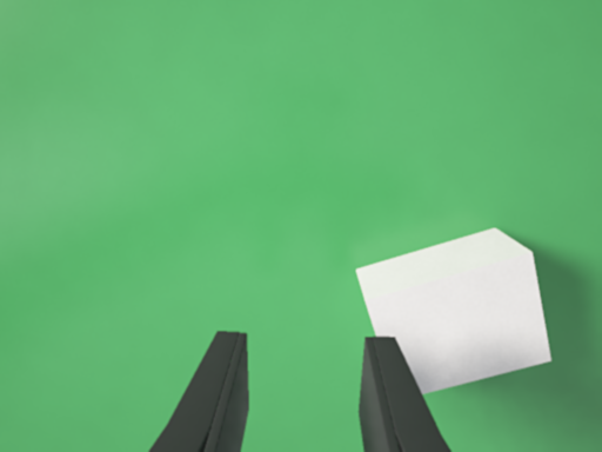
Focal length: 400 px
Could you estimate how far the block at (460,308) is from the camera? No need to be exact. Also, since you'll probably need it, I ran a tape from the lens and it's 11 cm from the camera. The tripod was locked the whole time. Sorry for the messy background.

11 cm

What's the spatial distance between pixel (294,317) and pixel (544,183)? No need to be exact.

9 cm

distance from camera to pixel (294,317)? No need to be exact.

14 cm

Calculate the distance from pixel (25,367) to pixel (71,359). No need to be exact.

2 cm

